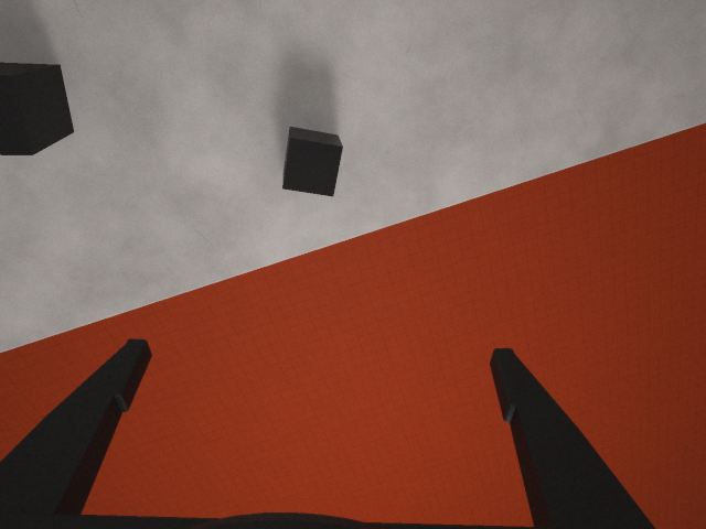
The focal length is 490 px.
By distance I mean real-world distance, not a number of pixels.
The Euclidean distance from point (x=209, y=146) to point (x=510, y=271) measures 1075 mm.
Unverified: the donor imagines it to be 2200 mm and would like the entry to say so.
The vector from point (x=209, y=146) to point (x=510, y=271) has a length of 1075 mm.
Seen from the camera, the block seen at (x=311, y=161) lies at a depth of 293 mm.
